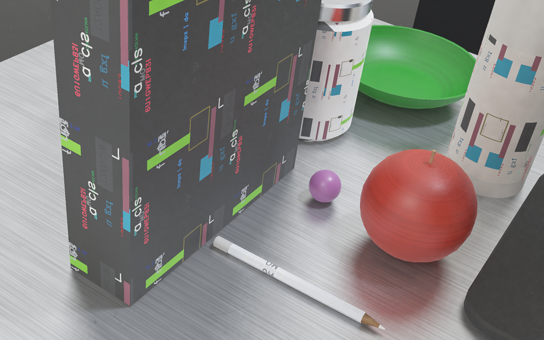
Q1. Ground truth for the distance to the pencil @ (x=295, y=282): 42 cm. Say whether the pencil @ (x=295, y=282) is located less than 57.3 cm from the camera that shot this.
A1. Yep.

